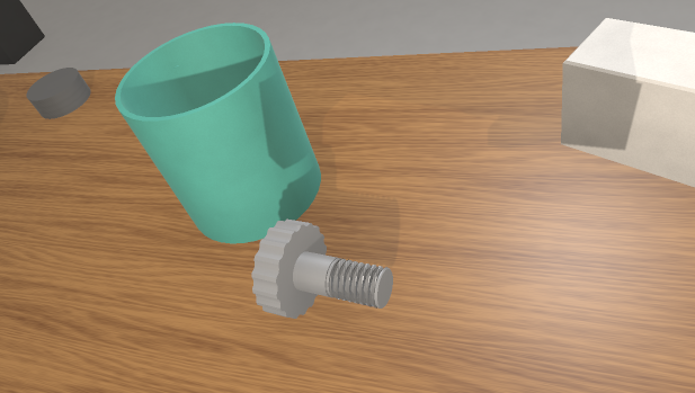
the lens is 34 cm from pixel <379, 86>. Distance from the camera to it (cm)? 34 cm
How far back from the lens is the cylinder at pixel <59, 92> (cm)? 40.5 cm
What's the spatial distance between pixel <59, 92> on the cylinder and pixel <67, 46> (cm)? 161.6 cm
